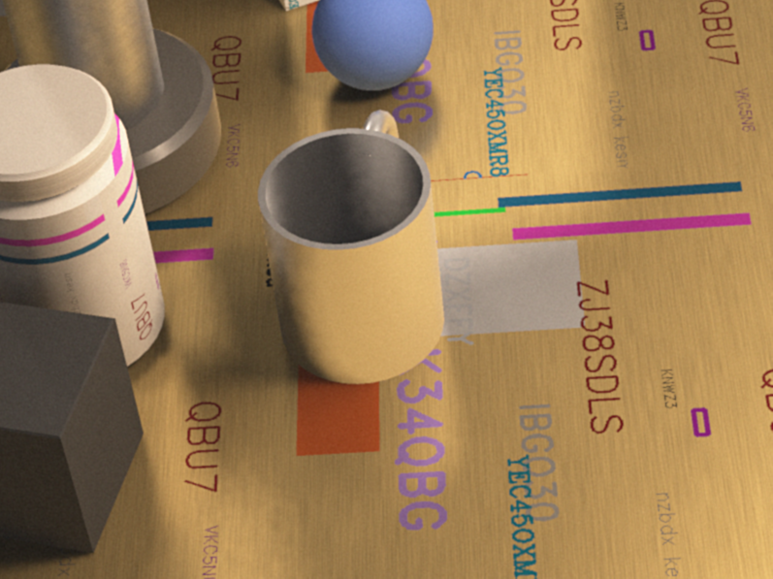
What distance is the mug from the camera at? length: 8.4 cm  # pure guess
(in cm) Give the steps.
Actual size ≈ 10.5 cm
Edges: (334, 130), (377, 380)
Size in pixels = sqrt((377 - 334)^2 + (380 - 130)^2) = 254 px
Focal length ≈ 2280 px
Distance from the camera = focal length * actual size / size in pixels = 2280 * 10.5 / 254 = 94.3 cm
